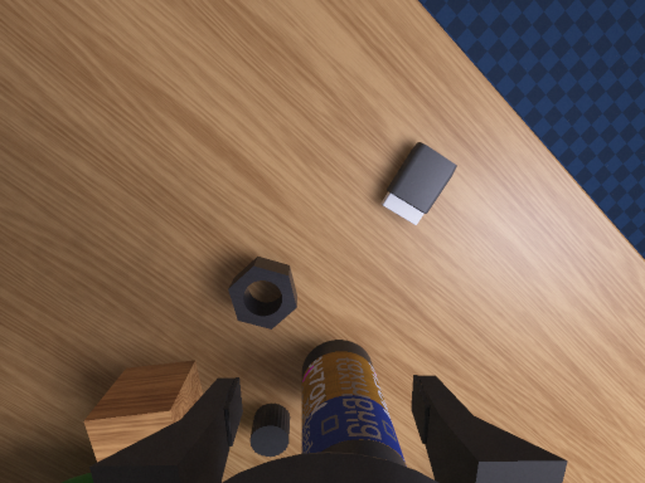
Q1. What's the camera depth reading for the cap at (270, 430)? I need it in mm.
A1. about 237 millimeters

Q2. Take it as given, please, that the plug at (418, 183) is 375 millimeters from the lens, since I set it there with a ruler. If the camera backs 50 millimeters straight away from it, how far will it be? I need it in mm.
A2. 425 millimeters

